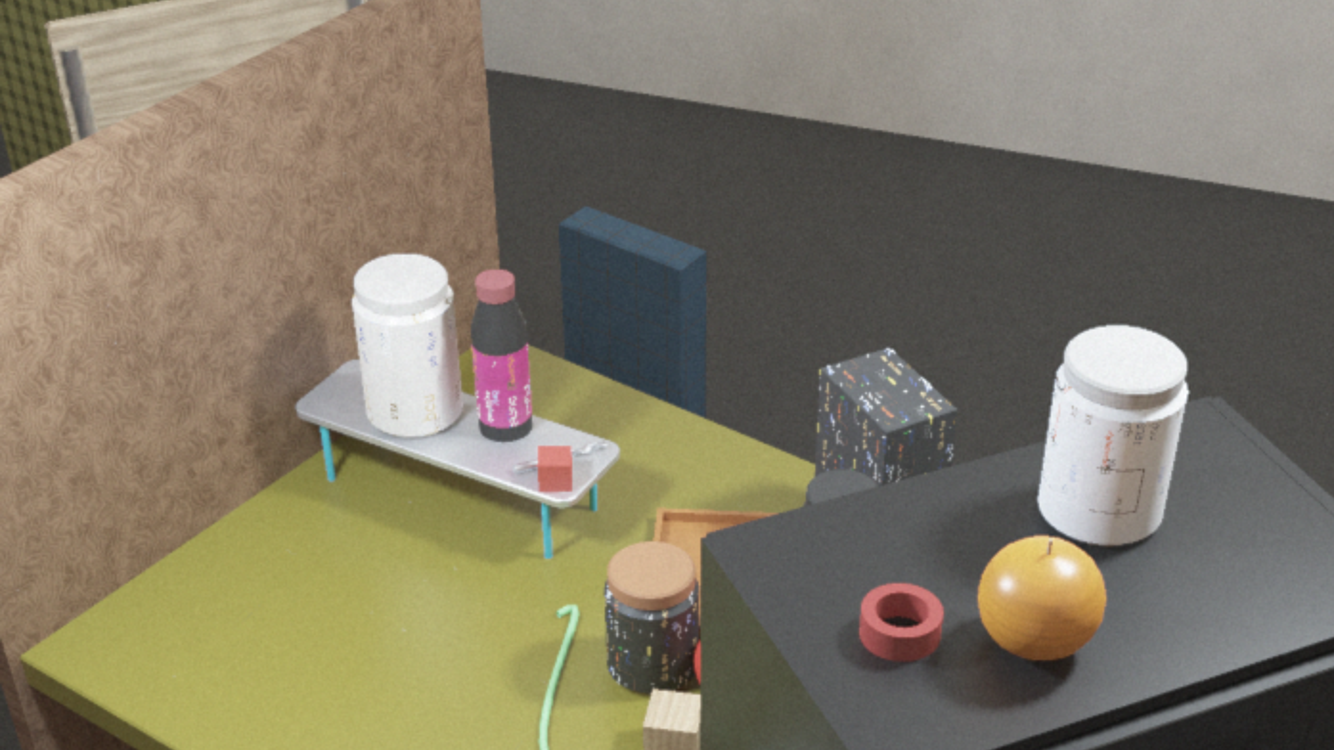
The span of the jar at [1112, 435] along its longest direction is 13.4 cm.
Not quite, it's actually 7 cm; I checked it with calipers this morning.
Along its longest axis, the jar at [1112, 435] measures 7 cm.
